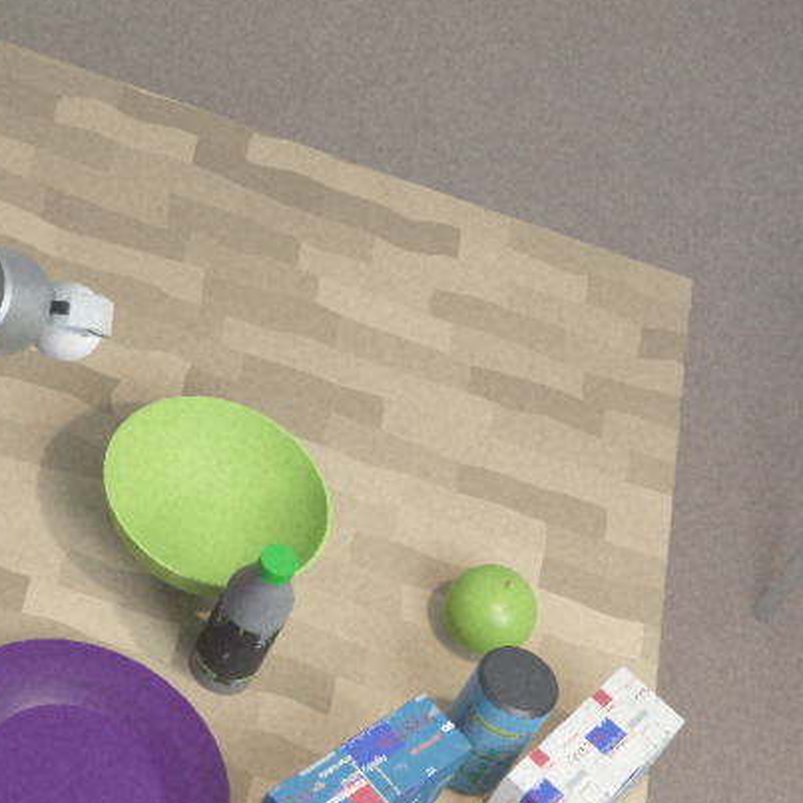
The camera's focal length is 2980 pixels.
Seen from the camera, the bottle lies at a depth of 7.4 ft.
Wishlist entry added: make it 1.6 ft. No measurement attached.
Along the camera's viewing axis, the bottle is 7.4 ft out.
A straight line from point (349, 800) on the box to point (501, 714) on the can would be 0.5 ft long.
